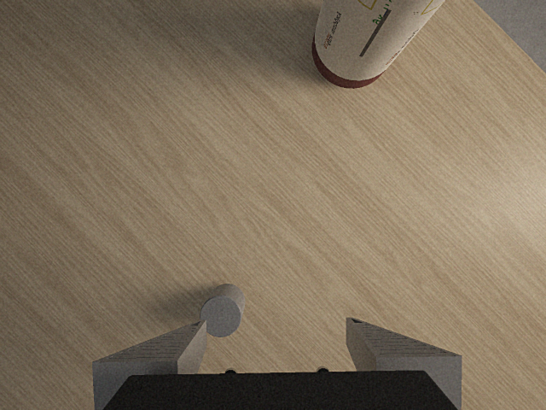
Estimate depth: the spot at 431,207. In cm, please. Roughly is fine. about 23 centimetres
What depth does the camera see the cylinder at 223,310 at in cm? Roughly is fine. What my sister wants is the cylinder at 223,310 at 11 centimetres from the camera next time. about 20 centimetres
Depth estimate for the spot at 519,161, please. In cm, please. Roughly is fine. about 23 centimetres
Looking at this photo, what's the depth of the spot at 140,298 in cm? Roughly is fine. about 23 centimetres
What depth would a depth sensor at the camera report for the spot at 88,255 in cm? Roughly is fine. about 23 centimetres
